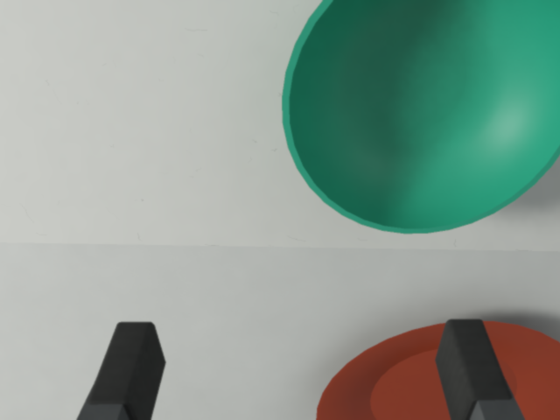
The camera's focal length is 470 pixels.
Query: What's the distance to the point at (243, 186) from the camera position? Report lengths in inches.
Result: 10.1in
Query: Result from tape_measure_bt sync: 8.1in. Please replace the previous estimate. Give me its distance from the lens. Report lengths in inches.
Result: 8.1in
